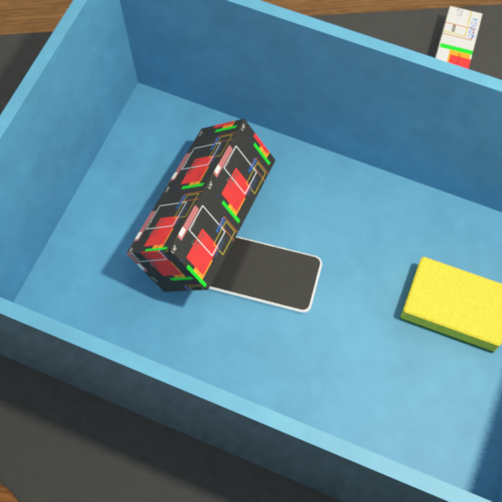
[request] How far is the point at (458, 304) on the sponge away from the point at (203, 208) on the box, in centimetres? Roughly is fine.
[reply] 30 cm
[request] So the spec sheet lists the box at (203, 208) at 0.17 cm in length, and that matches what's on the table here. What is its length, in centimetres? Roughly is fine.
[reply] 0.17 cm can't be right. It looks like about 21 cm.
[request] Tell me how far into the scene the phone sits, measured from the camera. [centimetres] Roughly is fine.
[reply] 95 cm
